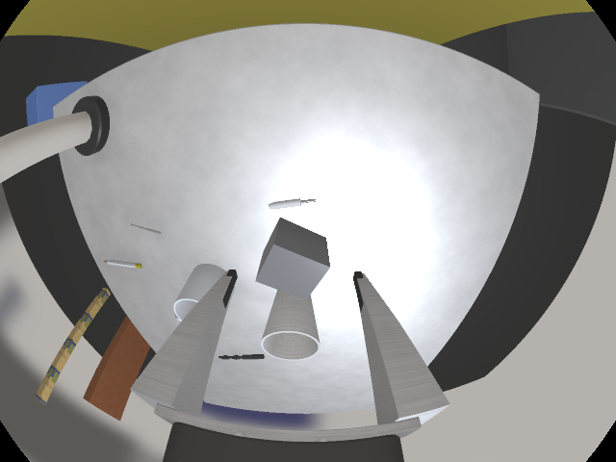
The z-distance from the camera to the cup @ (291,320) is 0.259 meters.
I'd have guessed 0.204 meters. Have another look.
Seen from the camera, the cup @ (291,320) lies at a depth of 0.259 meters.
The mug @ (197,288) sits 0.27 meters from the camera.
